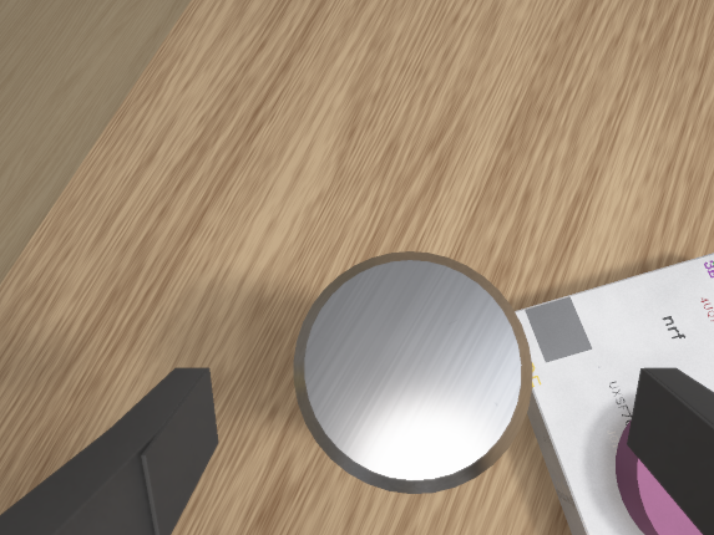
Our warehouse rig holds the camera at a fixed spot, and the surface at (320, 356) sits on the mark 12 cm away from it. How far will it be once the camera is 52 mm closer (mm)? 68
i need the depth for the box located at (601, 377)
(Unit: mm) 200
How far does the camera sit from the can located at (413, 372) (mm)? 116
